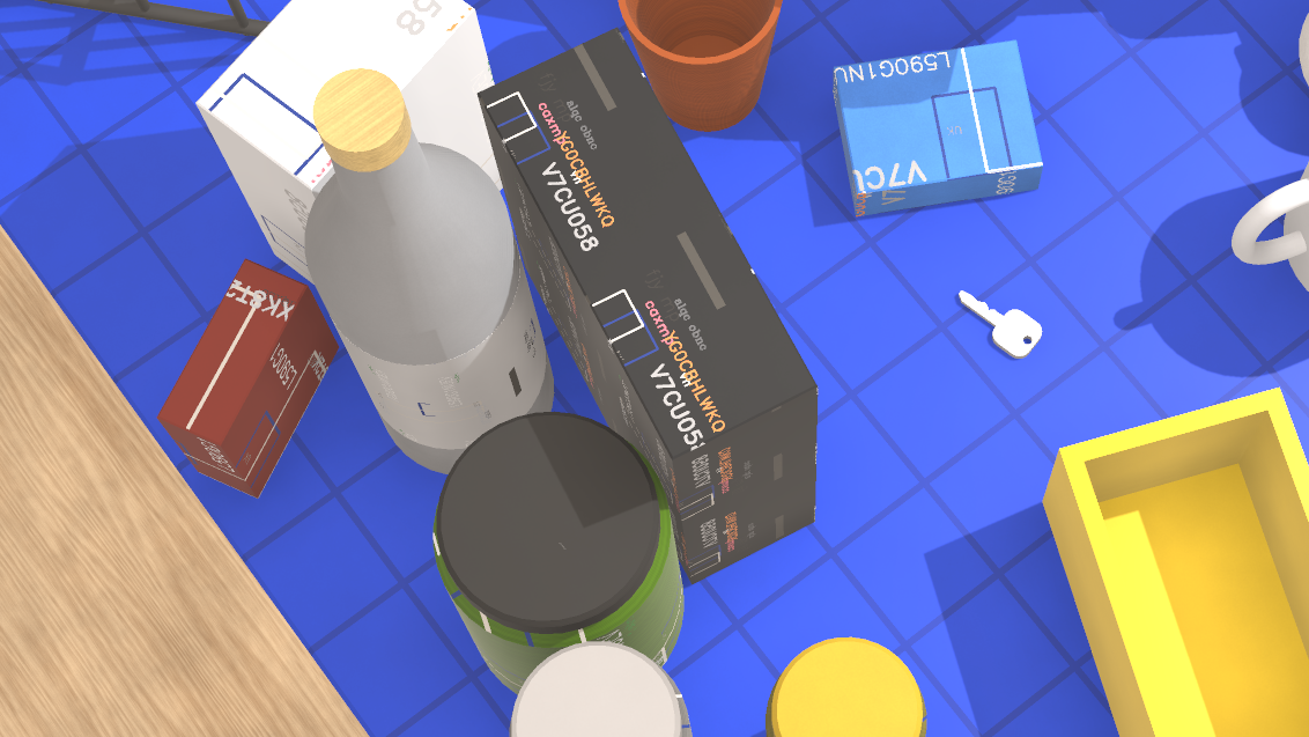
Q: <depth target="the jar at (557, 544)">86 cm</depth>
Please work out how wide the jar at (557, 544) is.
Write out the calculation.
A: Distance from the camera ~ 86.0 cm, as given
Endpoints: (439, 570), (670, 526)
Span in pixels = sqrt((670 - 439)**2 + (570 - 526)**2) = 235 px
Focal length ~ 2650 px
Real span = distance from the camera * span in pixels / focal length = 86.0 * 235 / 2650 = 7.6 cm
